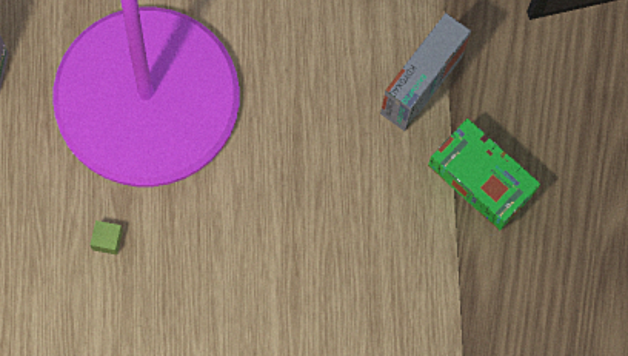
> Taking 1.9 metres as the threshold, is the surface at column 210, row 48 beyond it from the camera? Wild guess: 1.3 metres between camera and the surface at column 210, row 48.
no
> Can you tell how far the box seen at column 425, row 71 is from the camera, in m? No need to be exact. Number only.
1.5
